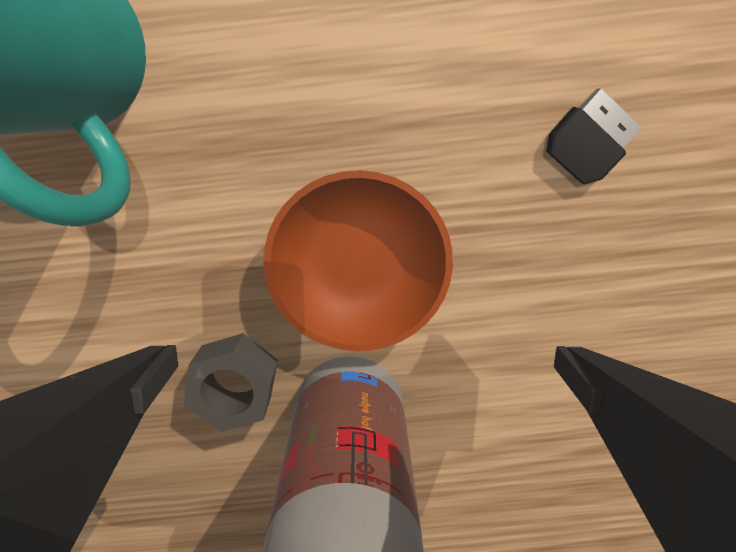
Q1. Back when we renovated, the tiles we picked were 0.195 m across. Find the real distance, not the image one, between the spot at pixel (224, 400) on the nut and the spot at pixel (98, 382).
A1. 0.155 m.

